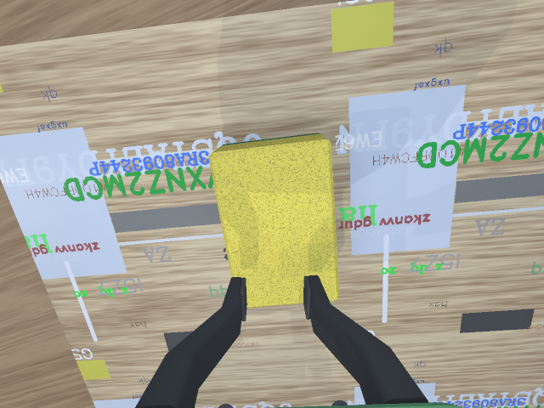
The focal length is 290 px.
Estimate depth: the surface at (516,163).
20 centimetres.
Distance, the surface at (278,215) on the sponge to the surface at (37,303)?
23 centimetres.
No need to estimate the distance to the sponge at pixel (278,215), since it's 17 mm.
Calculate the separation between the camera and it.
Roughly 17 centimetres. The 17 mm figure must have the wrong number or unit.
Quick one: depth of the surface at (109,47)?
18 centimetres.
